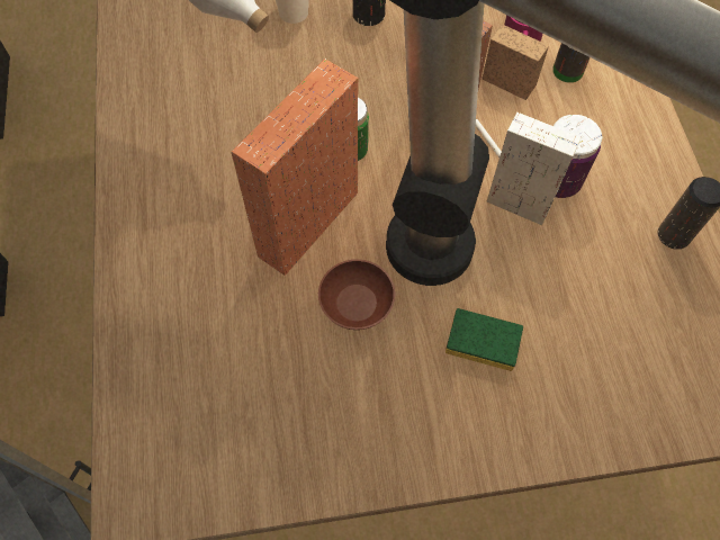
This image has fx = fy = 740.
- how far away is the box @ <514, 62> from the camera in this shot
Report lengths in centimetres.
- Estimated at 125 cm.
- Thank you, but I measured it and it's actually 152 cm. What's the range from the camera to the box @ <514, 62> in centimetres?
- That's given as 152 cm.
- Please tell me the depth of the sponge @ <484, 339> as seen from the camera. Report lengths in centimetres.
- 131 cm from the camera.
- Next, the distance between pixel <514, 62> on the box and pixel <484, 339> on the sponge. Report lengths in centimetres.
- I get 60 cm.
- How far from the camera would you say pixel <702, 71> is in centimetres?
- The camera is 77 cm from pixel <702, 71>.
